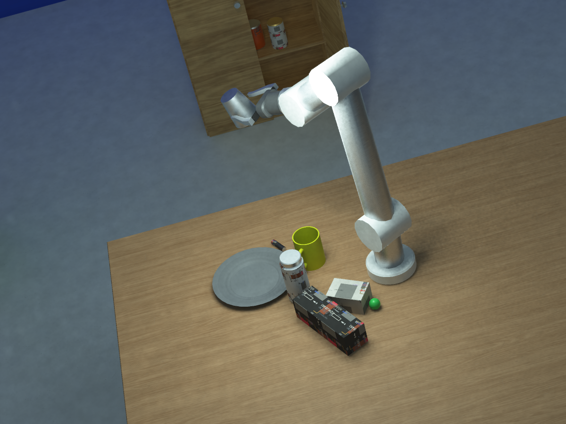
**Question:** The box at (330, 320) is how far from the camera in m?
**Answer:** 3.16 meters

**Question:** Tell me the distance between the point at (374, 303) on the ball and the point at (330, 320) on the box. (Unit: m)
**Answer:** 0.14 meters

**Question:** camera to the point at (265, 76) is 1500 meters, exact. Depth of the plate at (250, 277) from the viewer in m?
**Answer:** 3.43 meters

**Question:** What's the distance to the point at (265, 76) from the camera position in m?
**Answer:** Roughly 5.51 meters. The 1500 meters figure must have the wrong number or unit.

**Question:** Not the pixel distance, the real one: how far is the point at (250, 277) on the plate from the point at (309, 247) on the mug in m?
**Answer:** 0.19 meters

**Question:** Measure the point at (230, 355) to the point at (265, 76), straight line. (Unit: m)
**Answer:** 2.47 meters

